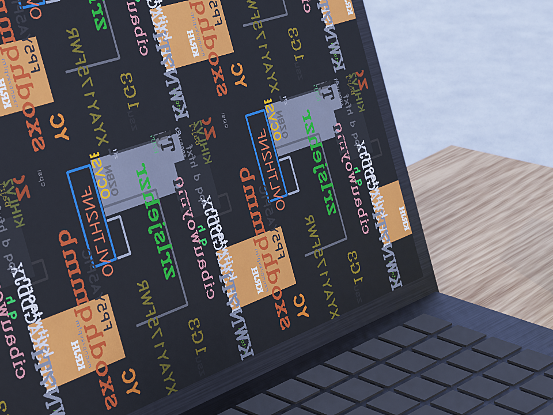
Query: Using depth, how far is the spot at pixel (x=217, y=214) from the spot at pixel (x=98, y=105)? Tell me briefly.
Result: Around 7.5 centimetres.
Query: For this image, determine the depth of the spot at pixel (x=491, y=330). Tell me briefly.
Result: I'd estimate 81 centimetres.
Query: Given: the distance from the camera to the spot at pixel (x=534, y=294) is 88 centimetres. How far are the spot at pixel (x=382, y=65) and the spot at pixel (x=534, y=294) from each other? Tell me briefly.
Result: Straight line: 276 centimetres.
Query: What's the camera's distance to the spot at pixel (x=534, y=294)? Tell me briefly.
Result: It's 88 centimetres.
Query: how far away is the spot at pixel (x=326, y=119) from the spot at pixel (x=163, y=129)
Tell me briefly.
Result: It comes to 10.1 centimetres.
